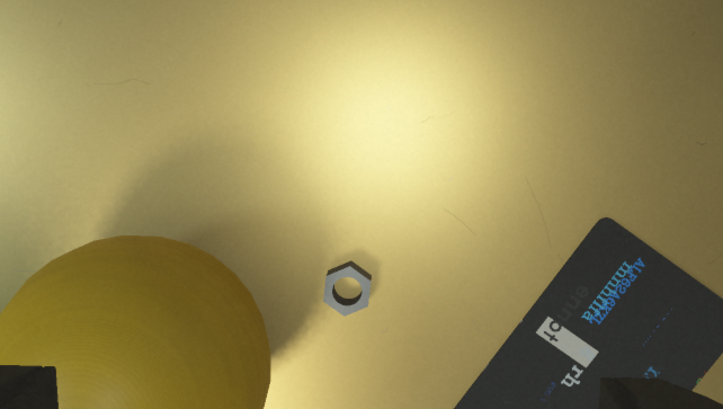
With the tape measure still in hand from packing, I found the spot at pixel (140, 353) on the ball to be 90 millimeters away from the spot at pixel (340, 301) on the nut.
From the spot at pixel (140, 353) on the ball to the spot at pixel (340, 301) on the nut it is 90 millimeters.
